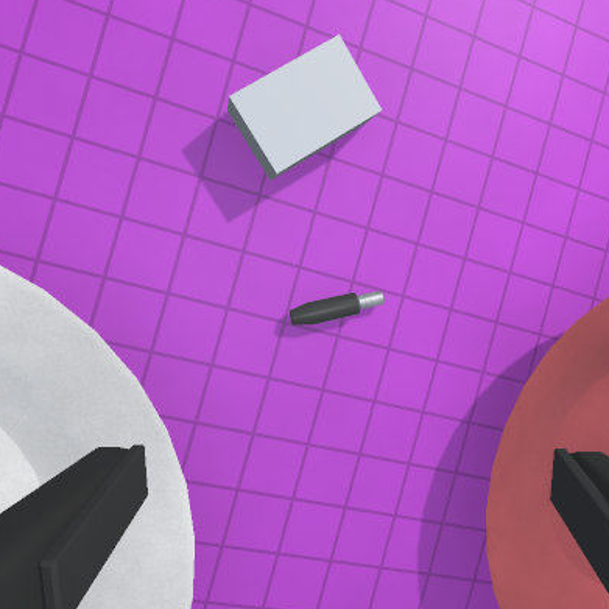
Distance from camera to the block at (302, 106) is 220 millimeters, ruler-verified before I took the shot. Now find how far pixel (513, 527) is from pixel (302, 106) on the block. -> 227 millimeters
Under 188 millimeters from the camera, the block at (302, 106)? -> no
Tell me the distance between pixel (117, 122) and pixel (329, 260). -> 112 millimeters
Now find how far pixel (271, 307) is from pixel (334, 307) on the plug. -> 30 millimeters
